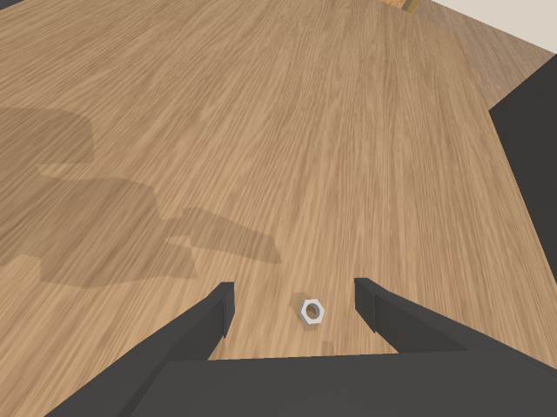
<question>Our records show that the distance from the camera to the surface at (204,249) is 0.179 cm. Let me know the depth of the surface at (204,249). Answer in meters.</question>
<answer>I think there's been a mix-up: it looks like 0.179 meters, not 0.179 cm.</answer>
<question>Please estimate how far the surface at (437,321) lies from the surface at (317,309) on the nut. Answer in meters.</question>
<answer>0.104 meters.</answer>
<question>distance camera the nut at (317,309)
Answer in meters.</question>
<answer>0.173 meters.</answer>
